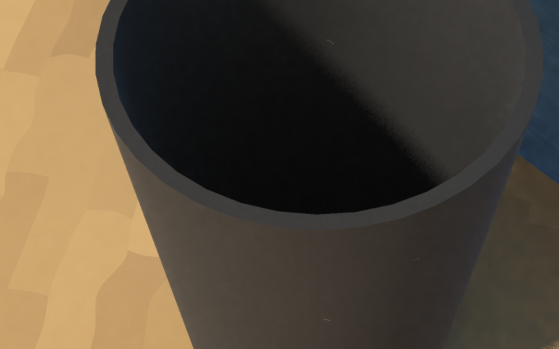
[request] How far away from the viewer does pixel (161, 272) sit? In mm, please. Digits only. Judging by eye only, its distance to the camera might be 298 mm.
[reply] 362
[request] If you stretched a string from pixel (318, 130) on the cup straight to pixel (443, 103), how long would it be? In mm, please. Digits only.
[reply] 34
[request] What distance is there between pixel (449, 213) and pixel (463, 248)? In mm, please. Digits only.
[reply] 21
